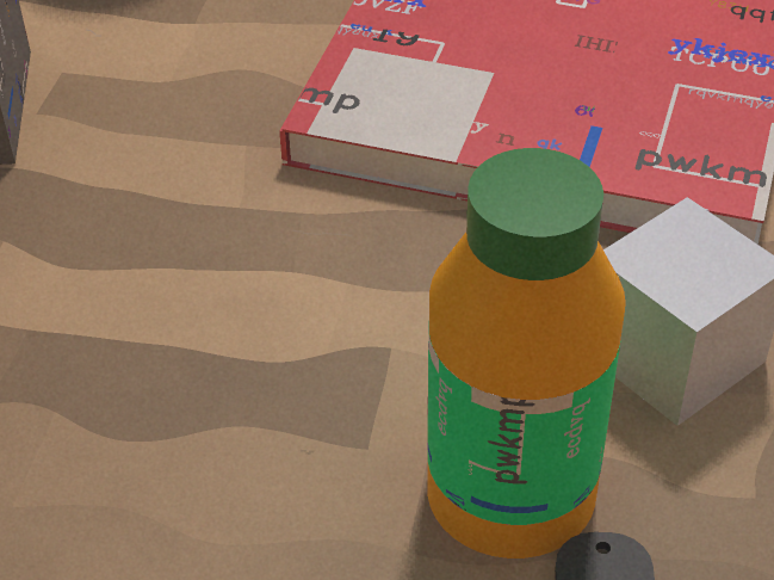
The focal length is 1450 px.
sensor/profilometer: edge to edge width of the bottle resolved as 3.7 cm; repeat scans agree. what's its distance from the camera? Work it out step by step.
Actual size = 3.7 cm, as given
Edges: (428, 349), (618, 356)
Size in the image = sqrt((618 - 428)**2 + (356 - 349)**2) = 190 px
Distance from the camera = focal length * actual size / size in the image = 1450 * 3.7 / 190 = 28.2 cm
